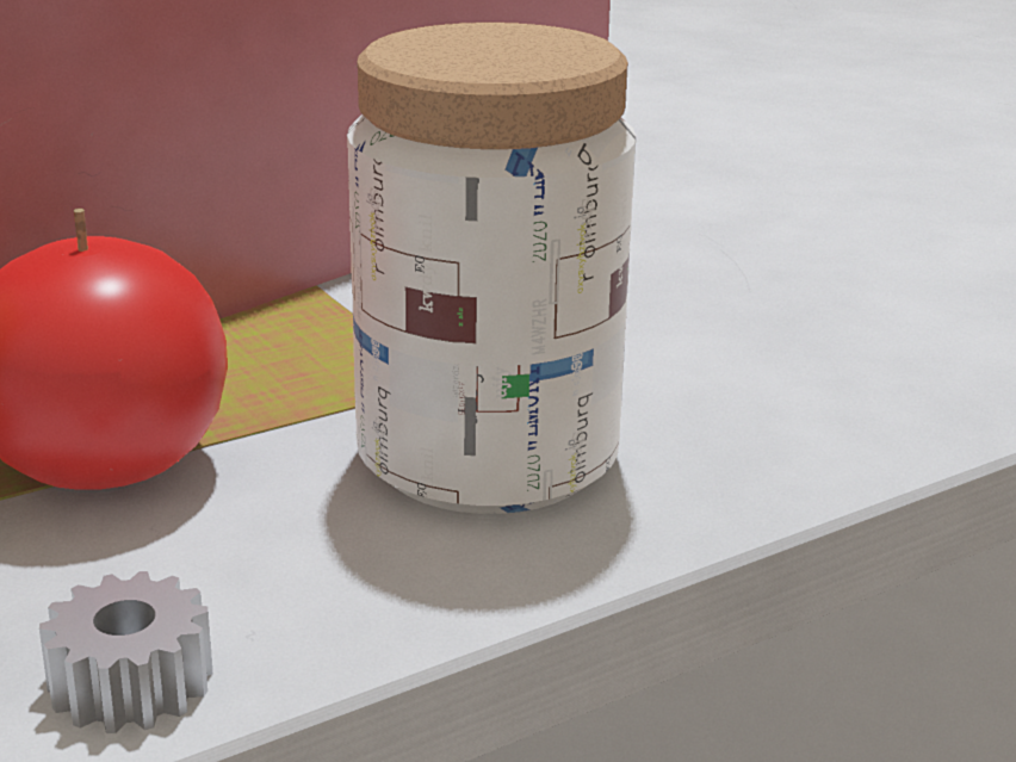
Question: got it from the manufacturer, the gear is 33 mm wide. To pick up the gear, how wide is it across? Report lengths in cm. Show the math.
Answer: Physical size ≈ 3.3 cm, as given
No estimate is needed, so the answer is 3.3 cm.
